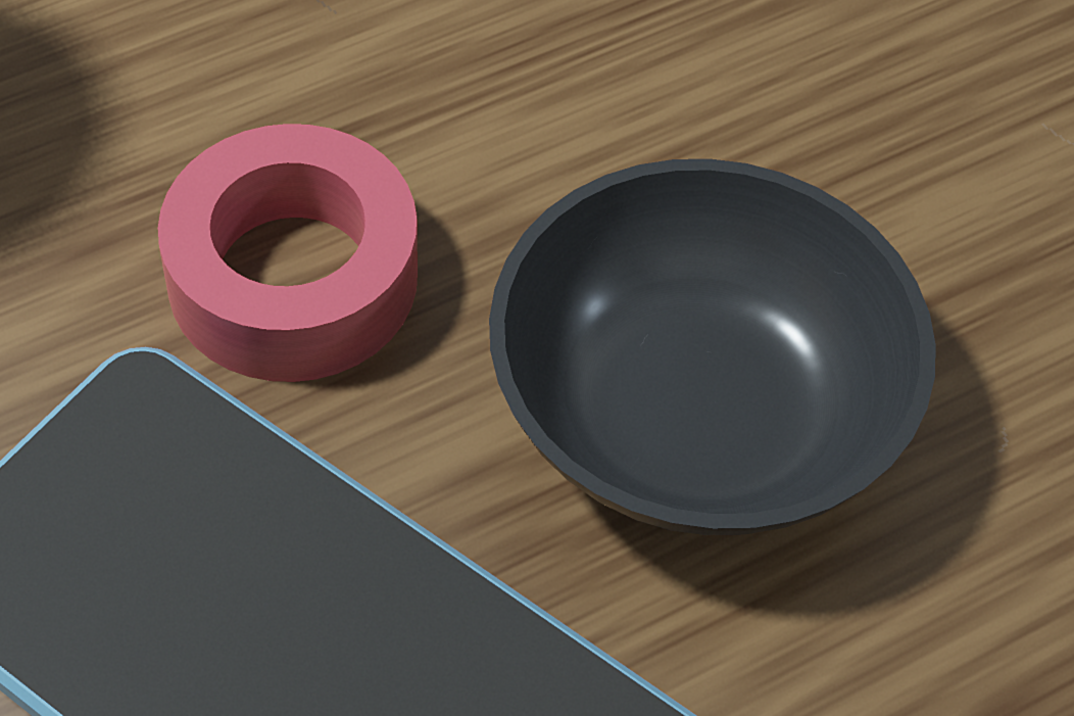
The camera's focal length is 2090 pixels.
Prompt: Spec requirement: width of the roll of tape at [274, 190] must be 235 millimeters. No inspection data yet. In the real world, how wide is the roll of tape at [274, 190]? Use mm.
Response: 52

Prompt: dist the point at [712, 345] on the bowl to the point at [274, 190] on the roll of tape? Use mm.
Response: 99

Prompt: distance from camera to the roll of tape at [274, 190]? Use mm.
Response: 447

